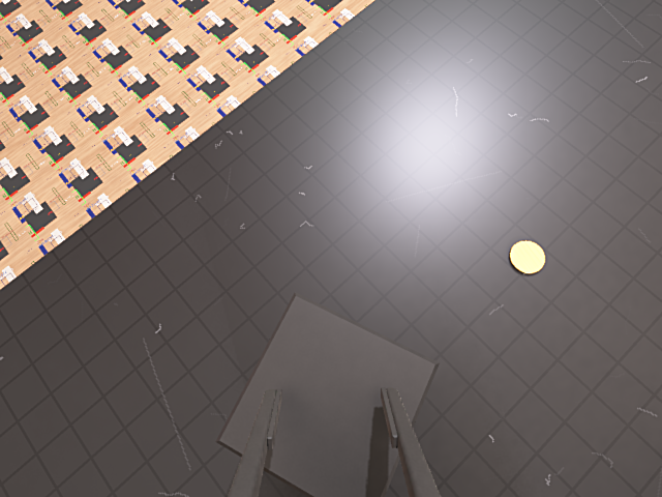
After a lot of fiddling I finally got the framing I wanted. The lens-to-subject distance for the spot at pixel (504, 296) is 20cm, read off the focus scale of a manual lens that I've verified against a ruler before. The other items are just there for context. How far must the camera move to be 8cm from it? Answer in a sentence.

It works out to 12cm.

